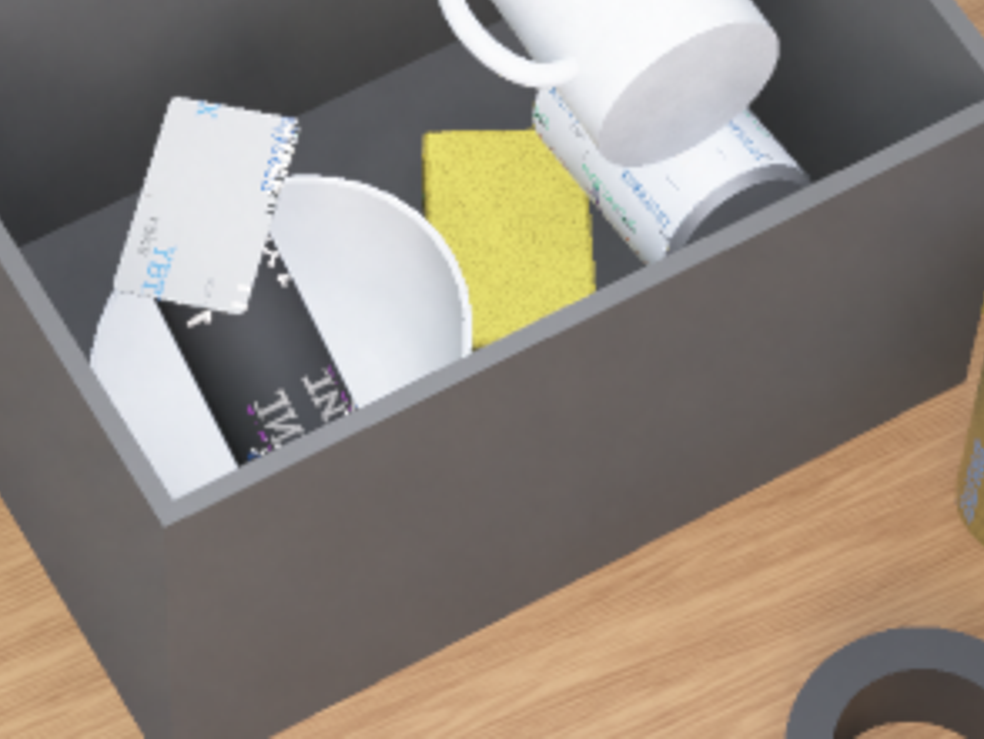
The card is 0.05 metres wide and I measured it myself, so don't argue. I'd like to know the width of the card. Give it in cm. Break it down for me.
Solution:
Actual span = 5.0 cm (your figure)
No estimate is needed, so the answer is 5.0 cm.
